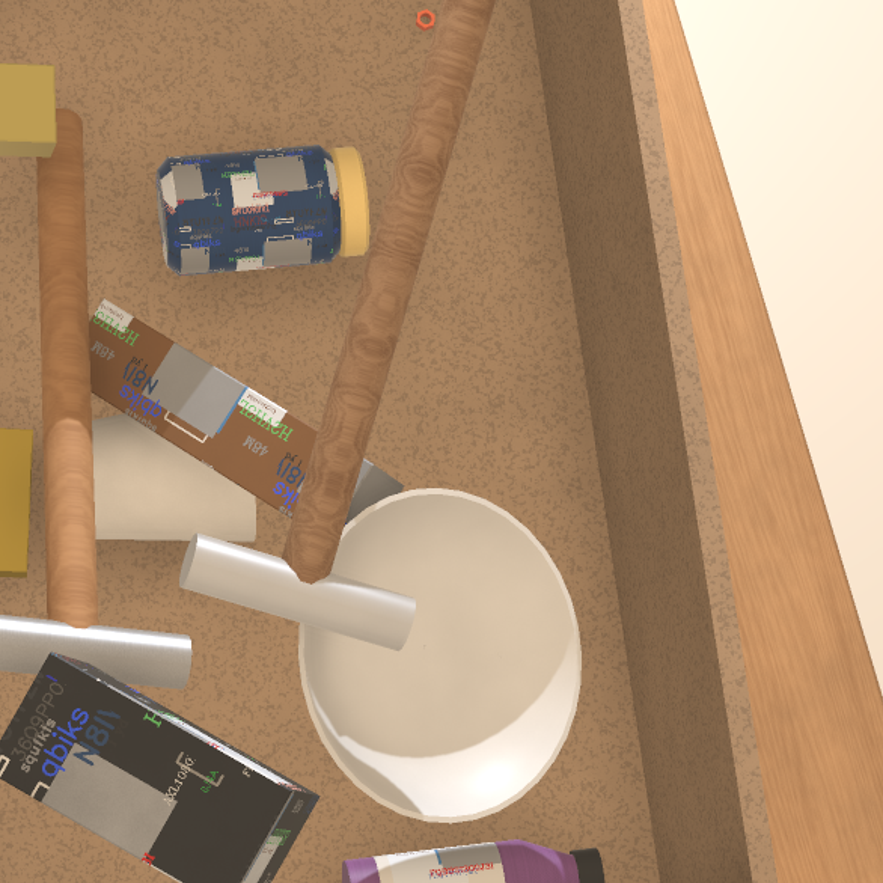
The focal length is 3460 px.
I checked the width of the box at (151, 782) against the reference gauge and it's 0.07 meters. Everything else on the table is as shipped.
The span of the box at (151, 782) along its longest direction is 0.15 meters.
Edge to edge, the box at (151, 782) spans 0.07 meters.
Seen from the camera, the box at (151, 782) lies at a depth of 1.7 meters.
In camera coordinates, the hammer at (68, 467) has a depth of 1.84 meters.
